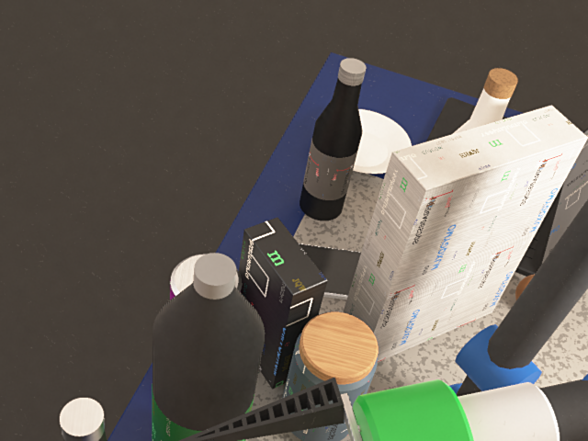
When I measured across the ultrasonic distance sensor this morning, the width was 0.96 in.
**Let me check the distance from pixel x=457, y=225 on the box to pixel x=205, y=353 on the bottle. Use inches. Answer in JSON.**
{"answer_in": 11.8}

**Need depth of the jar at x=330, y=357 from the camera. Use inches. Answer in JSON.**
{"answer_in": 28}

